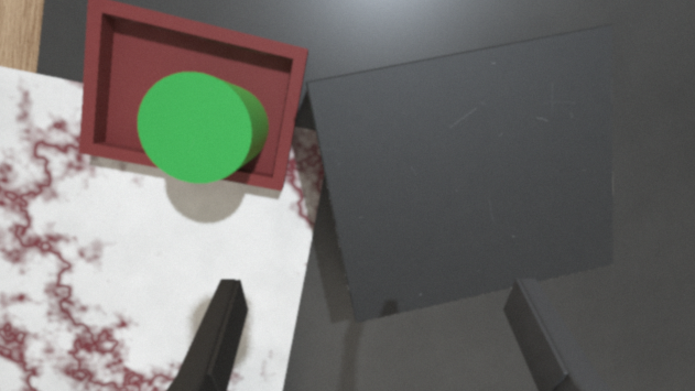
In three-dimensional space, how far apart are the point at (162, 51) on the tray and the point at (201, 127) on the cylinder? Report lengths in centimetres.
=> 8.4 cm.
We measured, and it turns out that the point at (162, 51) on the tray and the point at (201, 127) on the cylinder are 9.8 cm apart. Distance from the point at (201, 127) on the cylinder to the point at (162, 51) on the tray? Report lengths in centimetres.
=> 9.8 cm.
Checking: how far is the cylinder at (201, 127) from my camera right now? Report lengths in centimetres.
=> 17.9 cm.
